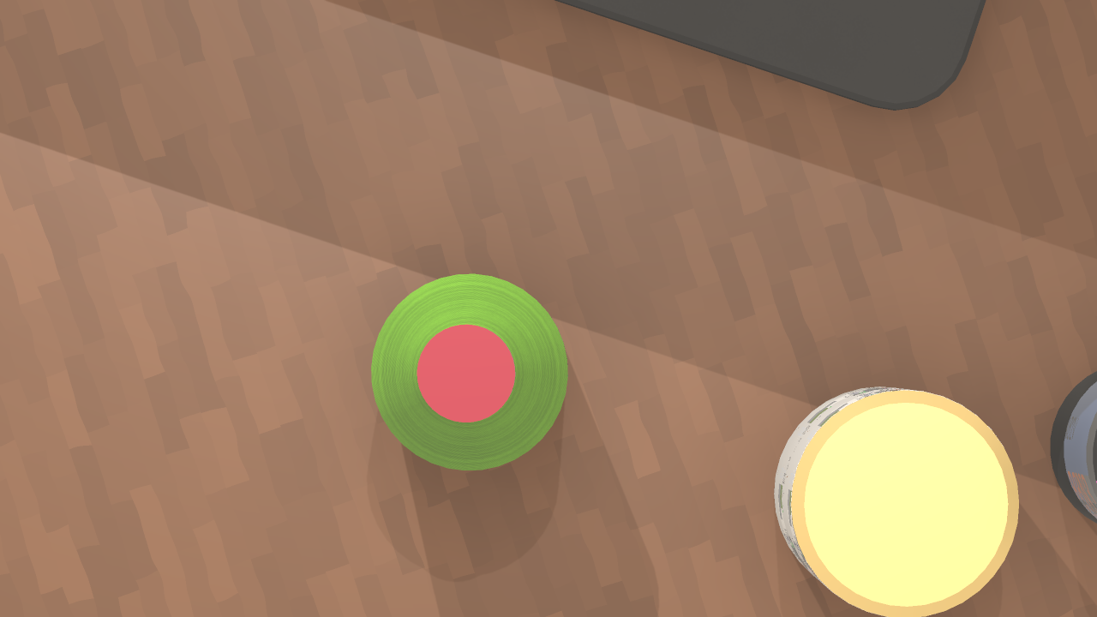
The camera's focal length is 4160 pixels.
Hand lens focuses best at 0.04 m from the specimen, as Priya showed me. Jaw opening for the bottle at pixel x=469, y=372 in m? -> about 0.06 m
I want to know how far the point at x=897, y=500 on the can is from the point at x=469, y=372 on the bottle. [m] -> about 0.16 m
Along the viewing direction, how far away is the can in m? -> about 1.35 m
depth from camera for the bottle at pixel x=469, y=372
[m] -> about 1.27 m
